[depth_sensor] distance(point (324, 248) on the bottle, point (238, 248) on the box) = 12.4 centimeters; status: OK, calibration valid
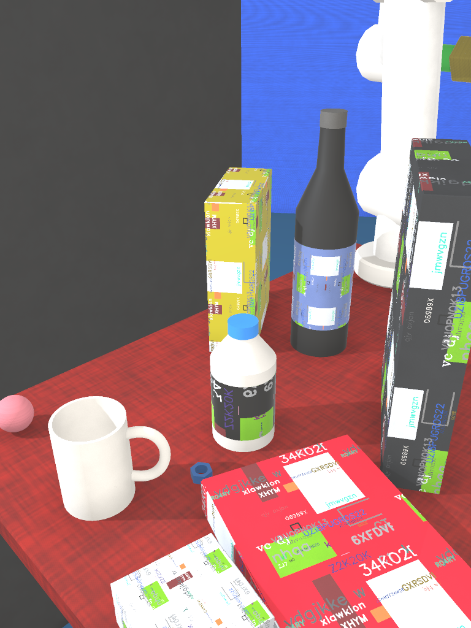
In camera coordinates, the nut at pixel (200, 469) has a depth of 69 centimeters.
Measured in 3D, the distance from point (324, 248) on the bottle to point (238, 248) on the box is 12.4 centimeters.
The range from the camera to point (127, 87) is 123.8 centimeters.
